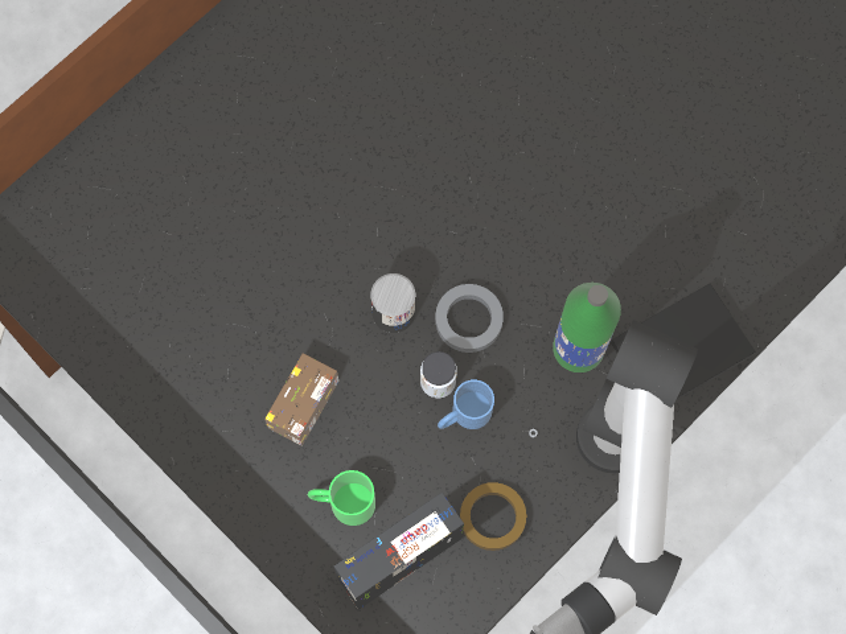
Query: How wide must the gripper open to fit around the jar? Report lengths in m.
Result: I'd put it at 0.06 m.
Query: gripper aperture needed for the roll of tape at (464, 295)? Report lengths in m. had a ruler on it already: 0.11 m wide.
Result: It's 0.11 m.
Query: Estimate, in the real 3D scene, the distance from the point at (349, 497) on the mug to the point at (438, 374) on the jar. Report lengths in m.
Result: 0.25 m
